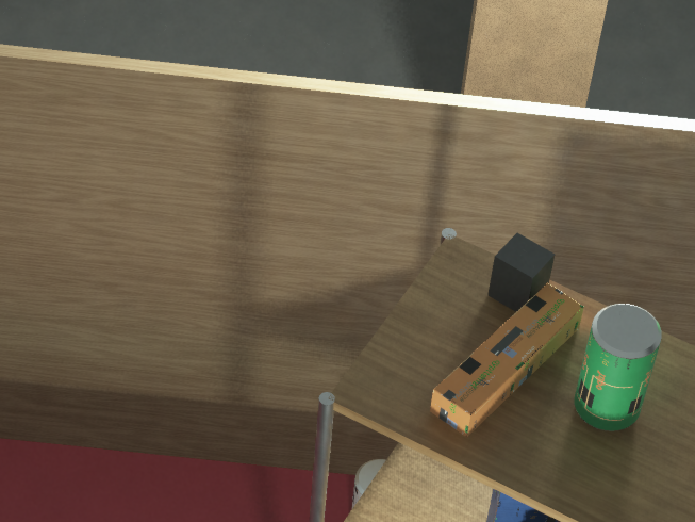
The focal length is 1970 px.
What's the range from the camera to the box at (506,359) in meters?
Around 1.91 m.
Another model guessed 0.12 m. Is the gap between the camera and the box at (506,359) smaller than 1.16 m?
No.
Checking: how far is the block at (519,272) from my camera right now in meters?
Around 1.95 m.
